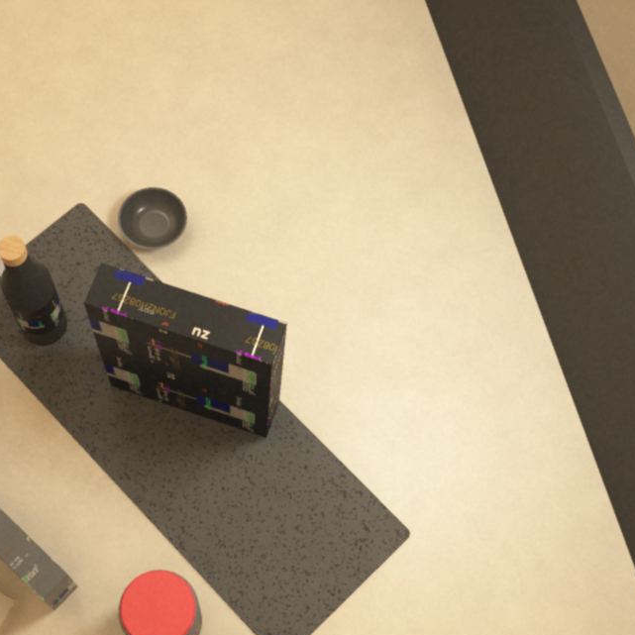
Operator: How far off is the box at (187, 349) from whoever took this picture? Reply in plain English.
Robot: 1.24 m, roughly.
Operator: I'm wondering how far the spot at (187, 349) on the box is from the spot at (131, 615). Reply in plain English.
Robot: Roughly 0.29 m.
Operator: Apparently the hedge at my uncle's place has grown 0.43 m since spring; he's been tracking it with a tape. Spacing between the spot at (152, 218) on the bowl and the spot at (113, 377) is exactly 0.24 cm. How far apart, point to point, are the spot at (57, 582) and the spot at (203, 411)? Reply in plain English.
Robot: Roughly 0.28 m in a straight line.
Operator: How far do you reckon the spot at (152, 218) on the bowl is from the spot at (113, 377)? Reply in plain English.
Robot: About 0.24 m, going by the photo. Is 0.24 cm a typo?
